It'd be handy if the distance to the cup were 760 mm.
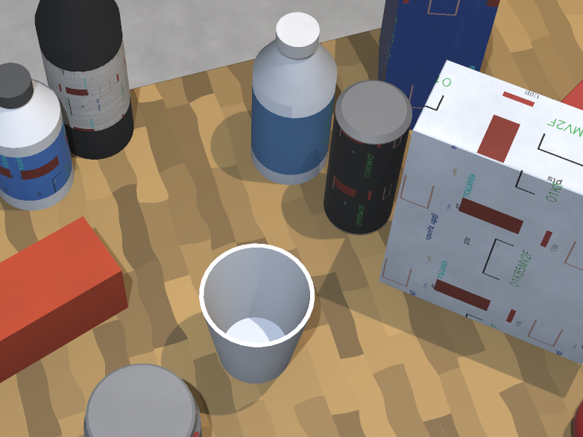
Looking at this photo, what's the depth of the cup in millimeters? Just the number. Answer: 915
